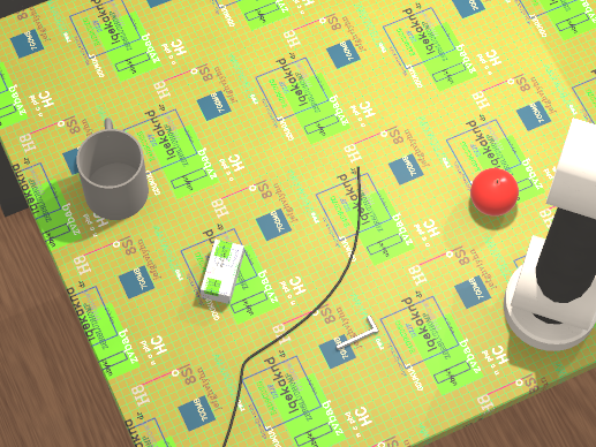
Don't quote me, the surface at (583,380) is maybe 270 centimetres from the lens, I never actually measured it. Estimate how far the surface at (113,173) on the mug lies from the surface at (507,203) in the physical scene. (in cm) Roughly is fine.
~56 centimetres
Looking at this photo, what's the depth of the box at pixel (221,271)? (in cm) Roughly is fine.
~237 centimetres
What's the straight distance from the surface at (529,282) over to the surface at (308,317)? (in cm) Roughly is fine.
~32 centimetres
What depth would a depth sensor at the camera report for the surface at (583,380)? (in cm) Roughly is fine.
~331 centimetres
